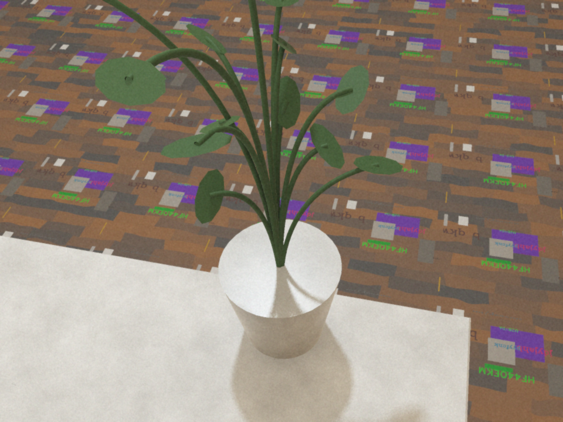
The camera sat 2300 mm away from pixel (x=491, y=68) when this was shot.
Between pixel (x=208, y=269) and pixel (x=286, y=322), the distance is 1254 mm.
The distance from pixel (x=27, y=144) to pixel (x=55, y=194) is 305 mm.
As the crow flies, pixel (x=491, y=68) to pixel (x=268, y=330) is 2096 mm.
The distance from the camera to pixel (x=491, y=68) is 2300 mm.
